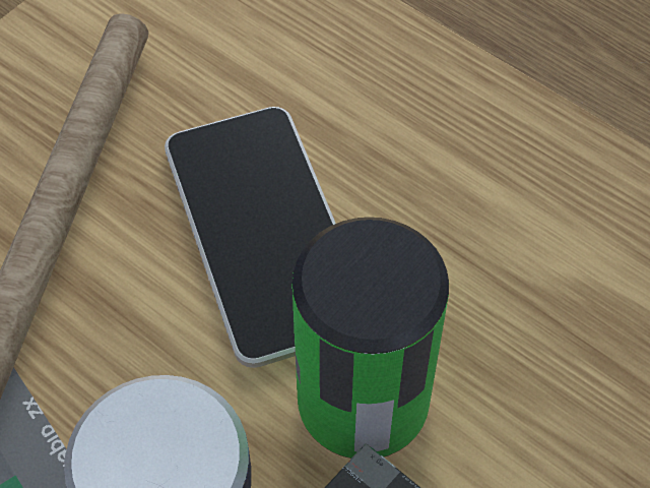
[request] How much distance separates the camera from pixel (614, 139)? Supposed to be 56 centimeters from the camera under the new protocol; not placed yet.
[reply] 69.9 centimeters
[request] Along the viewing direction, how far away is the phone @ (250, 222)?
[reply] 65.9 centimeters
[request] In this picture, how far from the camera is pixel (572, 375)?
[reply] 62 centimeters
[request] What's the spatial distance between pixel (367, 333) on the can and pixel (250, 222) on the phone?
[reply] 18.1 centimeters
